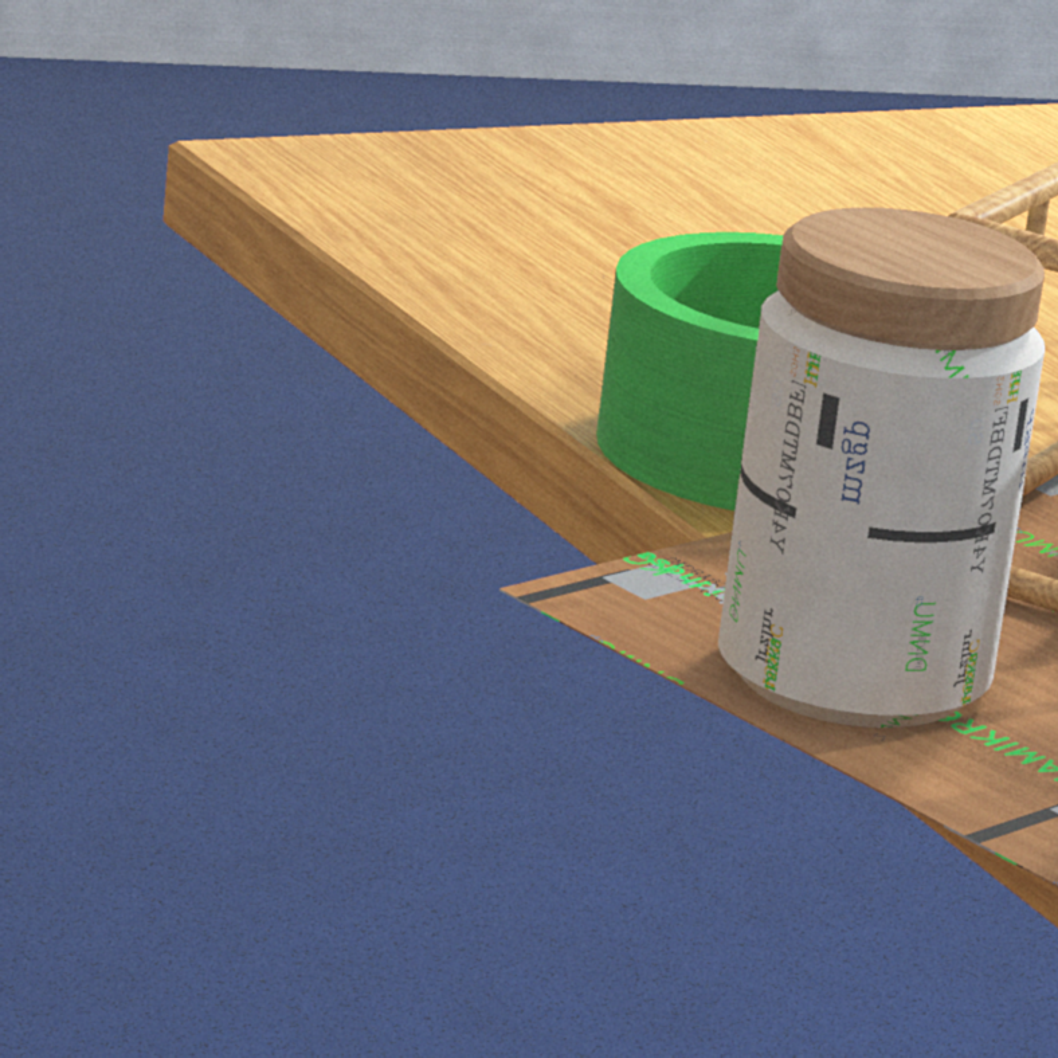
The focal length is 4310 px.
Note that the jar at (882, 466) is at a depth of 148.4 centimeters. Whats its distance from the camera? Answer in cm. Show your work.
Distance = 148.4 cm (given)
No estimate is needed, so the answer is 148.4 cm.
